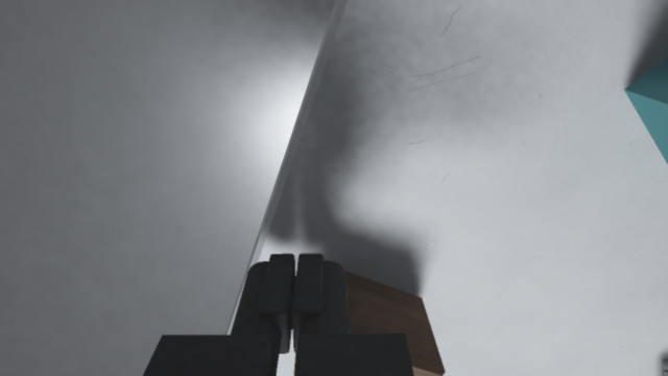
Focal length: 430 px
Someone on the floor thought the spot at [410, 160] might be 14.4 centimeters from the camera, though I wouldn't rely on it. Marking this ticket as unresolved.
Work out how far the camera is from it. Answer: about 12.4 centimeters
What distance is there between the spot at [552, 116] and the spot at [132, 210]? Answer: about 112.5 centimeters
